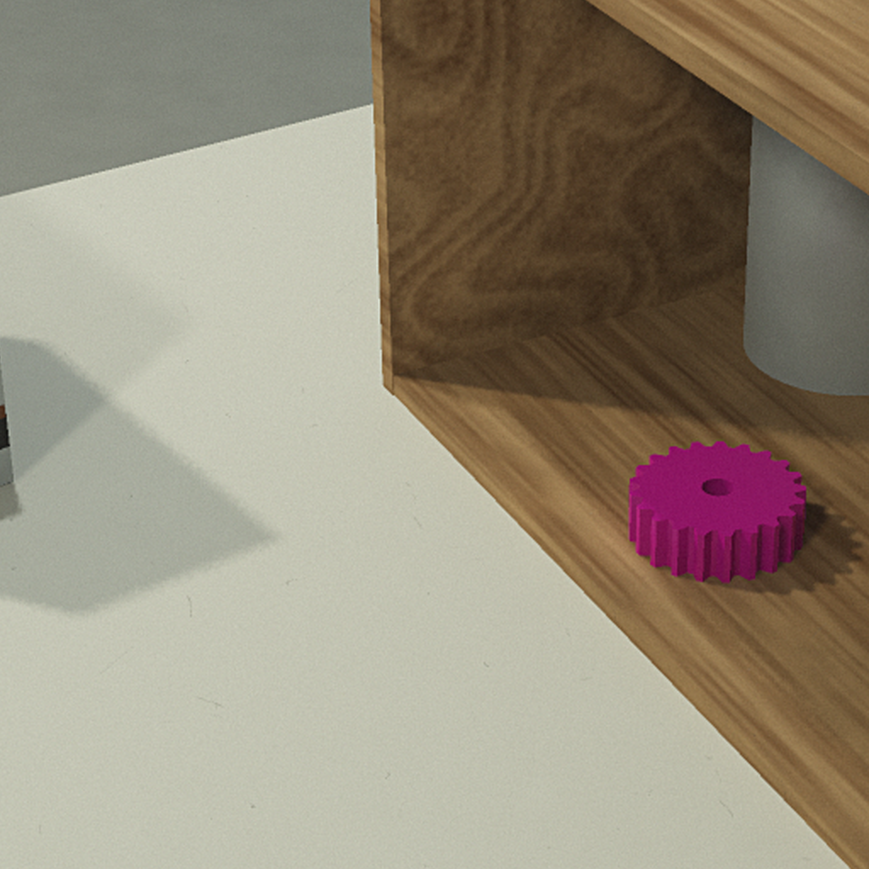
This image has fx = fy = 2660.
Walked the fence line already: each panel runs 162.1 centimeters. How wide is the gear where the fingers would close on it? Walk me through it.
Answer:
Distance ≈ 77.8 cm
Edges: (630, 507), (803, 516)
Span in the image = √((803 - 630)² + (516 - 507)²) = 173 px
True span = distance × span in the image / focal length = 77.8 × 173 / 2660 = 5.1 cm
